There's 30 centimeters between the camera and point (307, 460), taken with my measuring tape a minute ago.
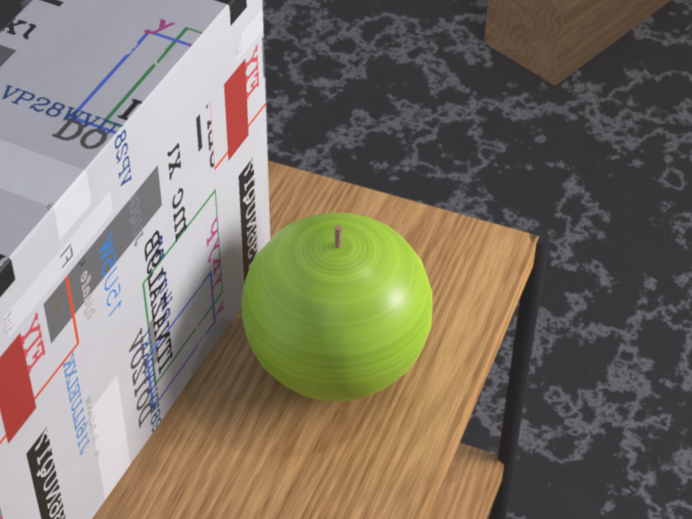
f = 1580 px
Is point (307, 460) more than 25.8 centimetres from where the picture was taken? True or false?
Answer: true
